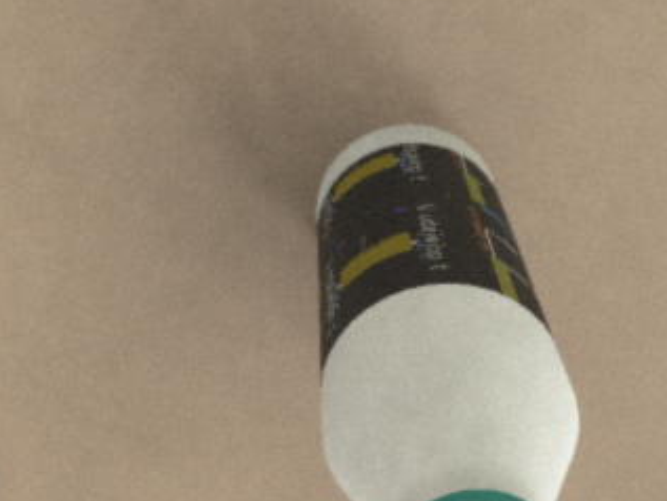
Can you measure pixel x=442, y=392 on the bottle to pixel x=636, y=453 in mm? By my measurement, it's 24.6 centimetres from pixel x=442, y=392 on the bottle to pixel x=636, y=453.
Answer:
Straight line: 246 millimetres.
